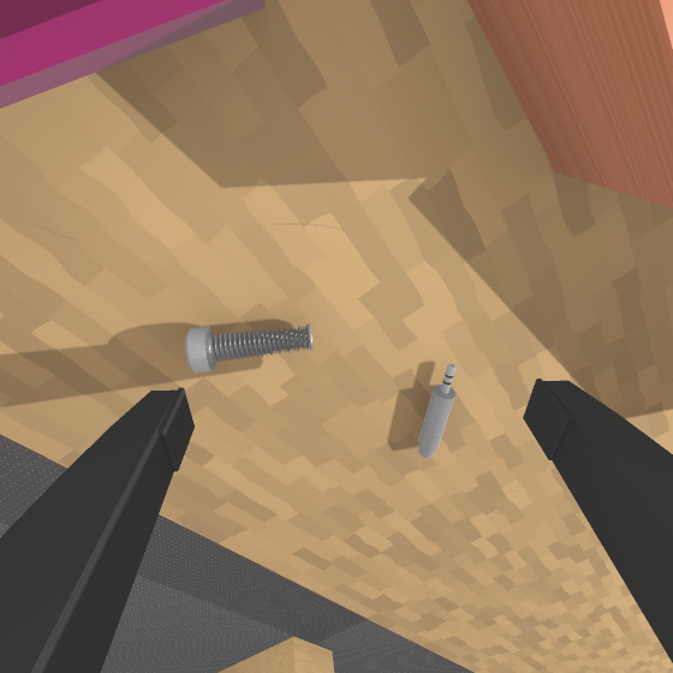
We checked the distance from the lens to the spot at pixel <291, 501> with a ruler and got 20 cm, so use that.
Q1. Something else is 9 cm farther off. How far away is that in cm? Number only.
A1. 29

